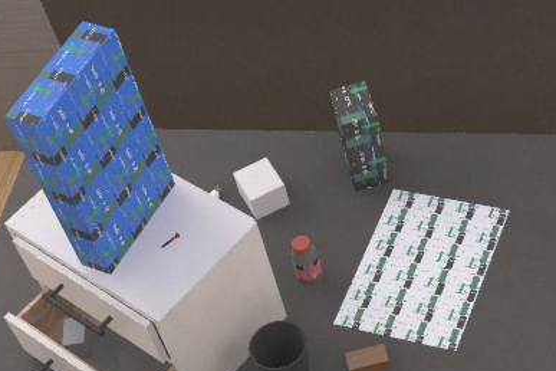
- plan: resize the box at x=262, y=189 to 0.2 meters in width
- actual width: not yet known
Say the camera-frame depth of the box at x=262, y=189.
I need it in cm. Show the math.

Physical size ≈ 7.3 cm
Edge pixels: (242, 197), (280, 179)
Apparent size = √((280 - 242)² + (197 - 179)²) = 42 px
Focal length ≈ 1280 px
Distance = focal length × physical size / apparent size = 1280 × 7.3 / 42 = 222.5 cm
